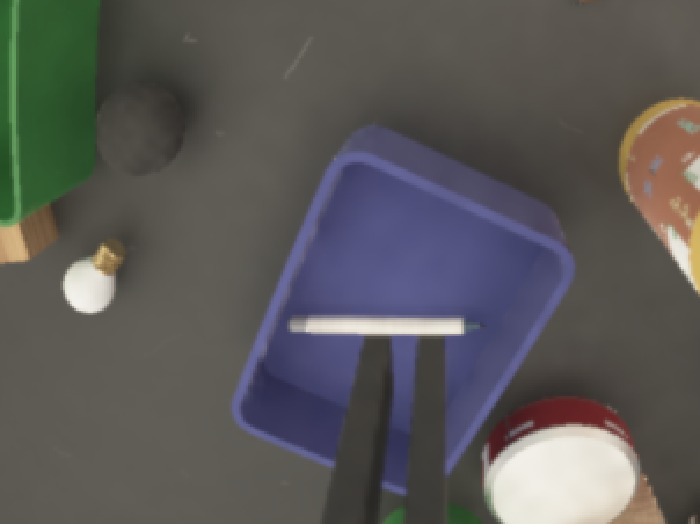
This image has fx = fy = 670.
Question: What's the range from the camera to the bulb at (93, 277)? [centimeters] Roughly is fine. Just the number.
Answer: 33

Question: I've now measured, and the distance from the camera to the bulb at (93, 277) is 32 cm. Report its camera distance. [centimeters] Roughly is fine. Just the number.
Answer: 32

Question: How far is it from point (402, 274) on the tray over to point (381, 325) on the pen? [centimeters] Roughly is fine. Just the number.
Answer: 3

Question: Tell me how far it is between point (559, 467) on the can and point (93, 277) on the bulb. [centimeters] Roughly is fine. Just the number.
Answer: 25

